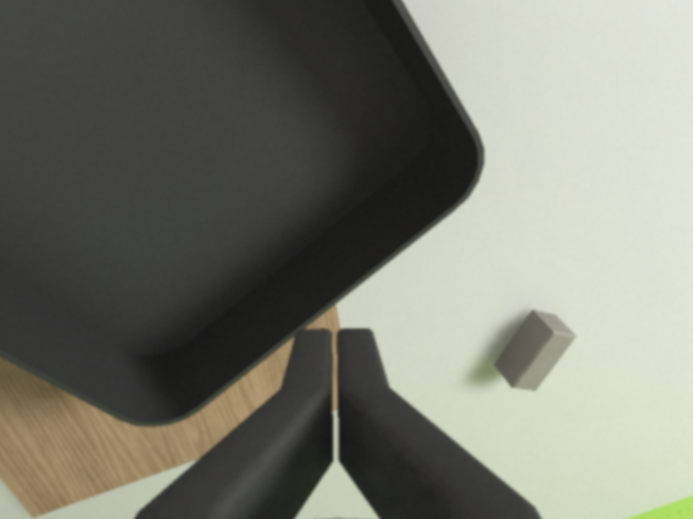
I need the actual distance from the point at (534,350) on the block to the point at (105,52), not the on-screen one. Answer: 31.9cm.
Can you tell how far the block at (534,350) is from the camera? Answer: 40.6cm.
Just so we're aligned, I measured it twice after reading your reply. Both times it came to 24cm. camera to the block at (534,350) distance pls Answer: 24cm.
